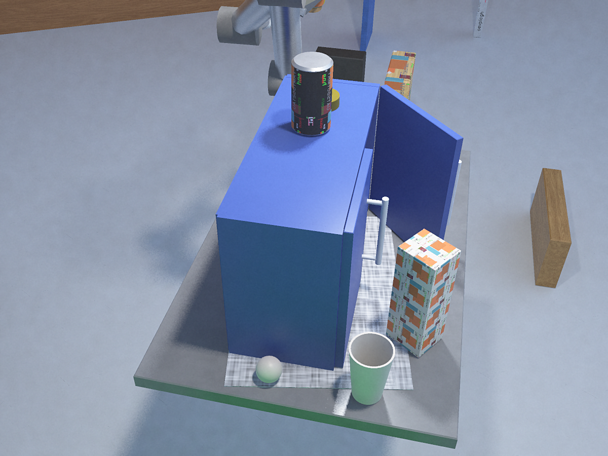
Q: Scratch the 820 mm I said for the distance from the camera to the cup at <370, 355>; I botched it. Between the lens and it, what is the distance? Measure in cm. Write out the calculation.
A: Physical span ≈ 5.9 cm
Opposite edges: (350, 368), (390, 368)
Span in the image = 390 - 350 = 40 px
Focal length ≈ 660 px
Depth = focal length × physical span / span in the image = 660 × 5.9 / 40 = 97.4 cm
